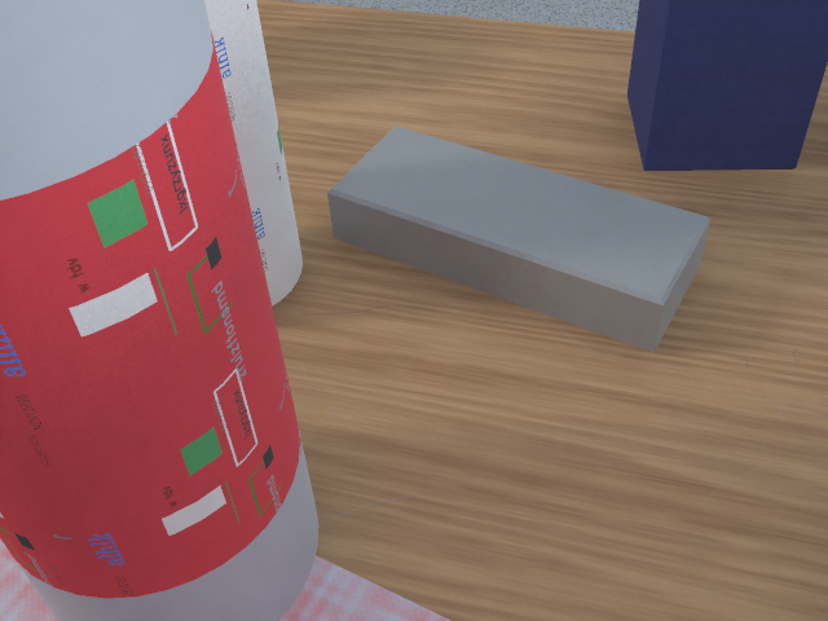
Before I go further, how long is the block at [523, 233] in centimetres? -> 12.7
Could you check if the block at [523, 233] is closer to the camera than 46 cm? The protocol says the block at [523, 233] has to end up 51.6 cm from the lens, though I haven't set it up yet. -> Yes.
